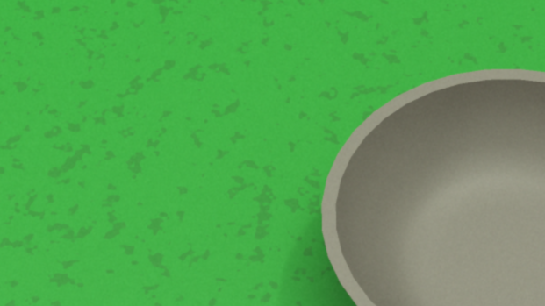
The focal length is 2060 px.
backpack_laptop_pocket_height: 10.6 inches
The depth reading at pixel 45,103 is 19.3 inches.
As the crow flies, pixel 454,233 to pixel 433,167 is 0.6 inches.
